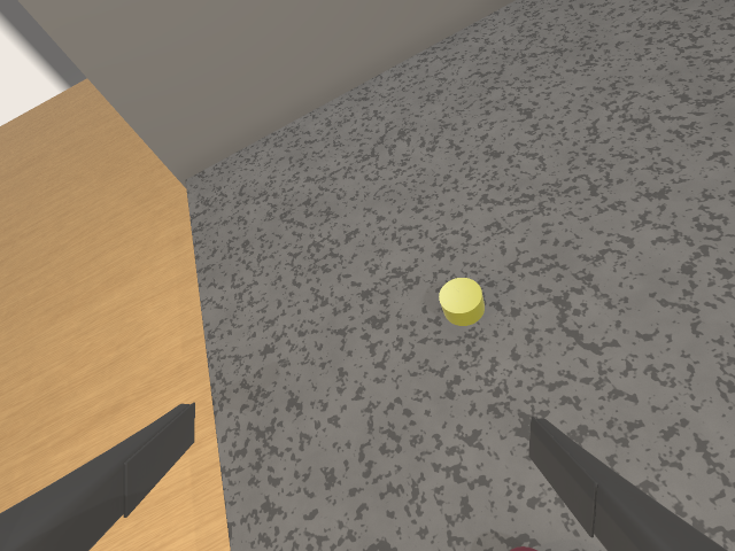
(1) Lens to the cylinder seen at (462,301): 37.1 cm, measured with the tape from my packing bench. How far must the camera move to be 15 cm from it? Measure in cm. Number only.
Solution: 22.1
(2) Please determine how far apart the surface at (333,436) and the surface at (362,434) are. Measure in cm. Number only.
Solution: 2.6
